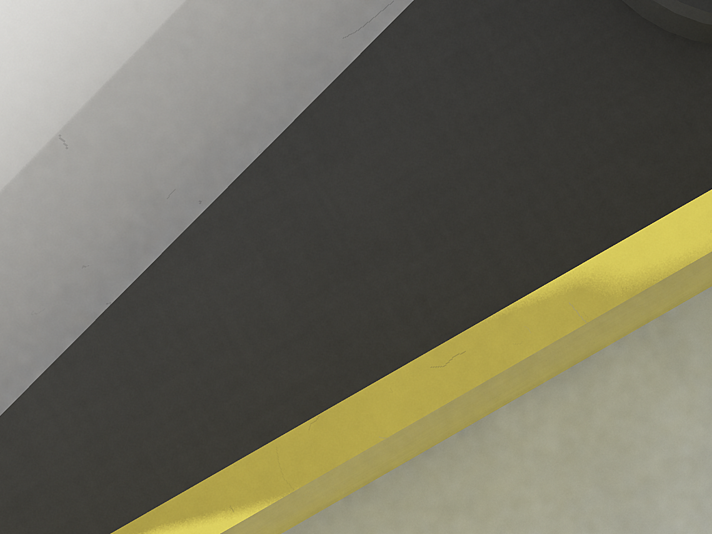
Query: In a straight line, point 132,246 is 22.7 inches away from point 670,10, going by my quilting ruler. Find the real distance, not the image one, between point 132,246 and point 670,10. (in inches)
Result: 22.7
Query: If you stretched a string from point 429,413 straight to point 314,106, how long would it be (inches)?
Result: 9
